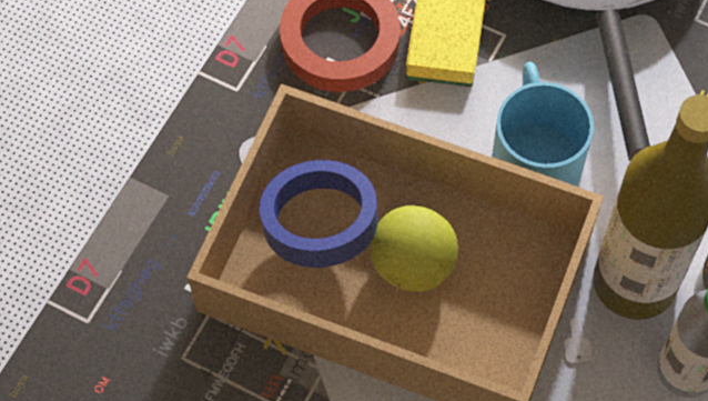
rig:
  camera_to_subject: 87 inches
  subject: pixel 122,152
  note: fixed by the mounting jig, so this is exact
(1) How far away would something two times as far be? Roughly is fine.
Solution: That would be 174 inches.
